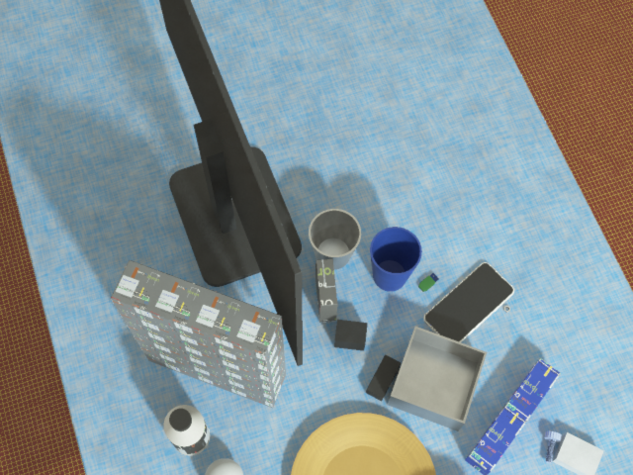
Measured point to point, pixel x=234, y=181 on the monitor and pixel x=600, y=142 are 1375 mm apart.
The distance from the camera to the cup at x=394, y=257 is 1480 mm.
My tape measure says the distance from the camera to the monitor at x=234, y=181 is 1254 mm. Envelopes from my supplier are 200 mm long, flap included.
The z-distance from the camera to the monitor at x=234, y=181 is 1254 mm.
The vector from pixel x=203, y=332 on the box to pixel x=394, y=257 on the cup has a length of 449 mm.
